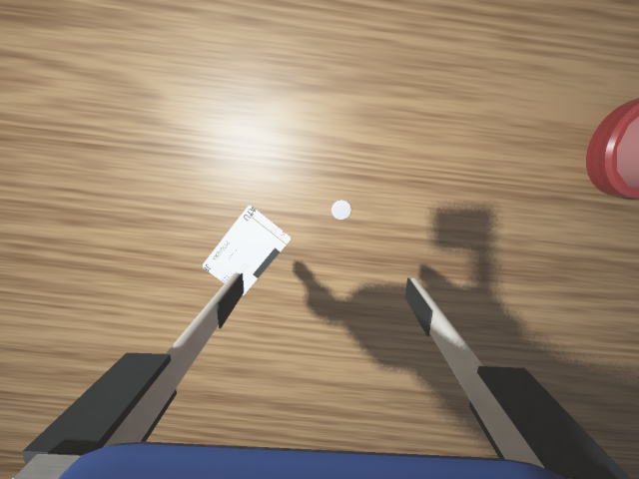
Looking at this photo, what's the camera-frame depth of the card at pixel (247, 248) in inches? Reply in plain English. It's roughly 10.6 inches from the lens.
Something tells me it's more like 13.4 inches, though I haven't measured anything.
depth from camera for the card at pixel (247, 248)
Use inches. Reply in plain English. Depth: 10.6 inches.
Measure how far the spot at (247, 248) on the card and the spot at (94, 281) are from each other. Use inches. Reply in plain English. My estimate is 6.8 inches.
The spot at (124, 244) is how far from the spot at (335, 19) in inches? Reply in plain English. Looks like 11.6 inches.
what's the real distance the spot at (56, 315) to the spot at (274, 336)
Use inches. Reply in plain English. It's about 9.6 inches.
